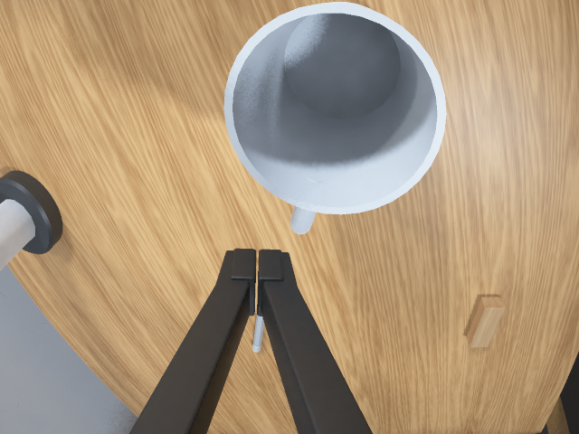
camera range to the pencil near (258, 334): 0.341 metres
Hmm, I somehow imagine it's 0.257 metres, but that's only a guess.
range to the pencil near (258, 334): 0.341 metres
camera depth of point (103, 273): 0.347 metres
